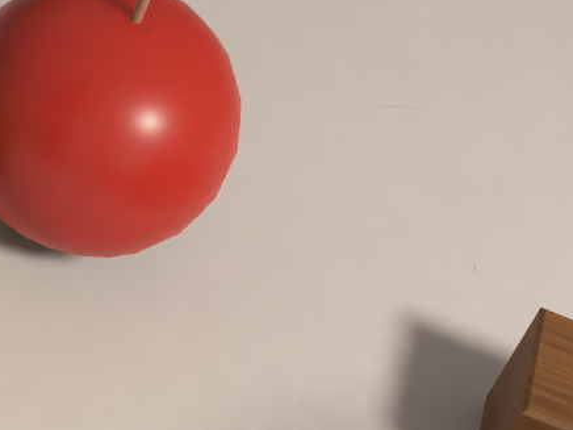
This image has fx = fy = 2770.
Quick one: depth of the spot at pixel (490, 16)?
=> Approximately 741 mm.
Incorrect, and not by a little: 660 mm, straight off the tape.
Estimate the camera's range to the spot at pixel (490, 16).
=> That's given as 660 mm.
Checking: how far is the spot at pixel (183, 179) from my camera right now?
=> Depth: 532 mm.
